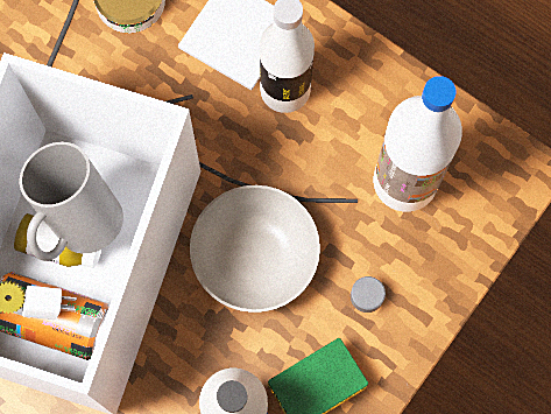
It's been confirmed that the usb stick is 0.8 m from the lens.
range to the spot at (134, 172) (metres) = 1.45
